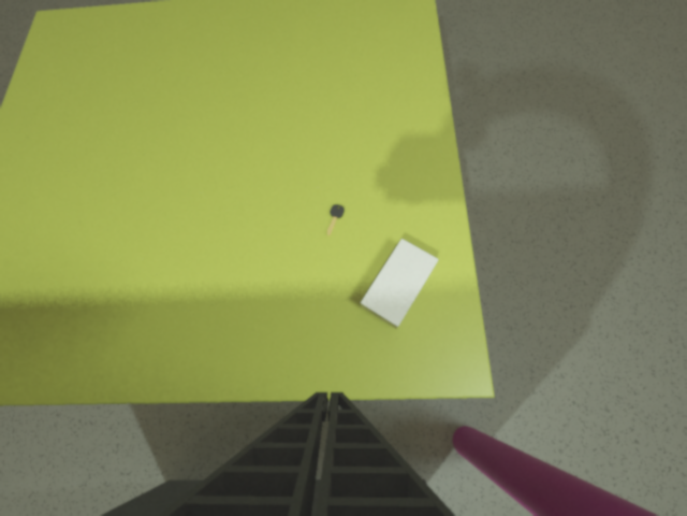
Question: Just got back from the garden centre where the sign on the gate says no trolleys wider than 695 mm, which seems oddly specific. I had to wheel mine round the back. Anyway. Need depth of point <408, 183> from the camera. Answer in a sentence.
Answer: It's about 518 mm away.

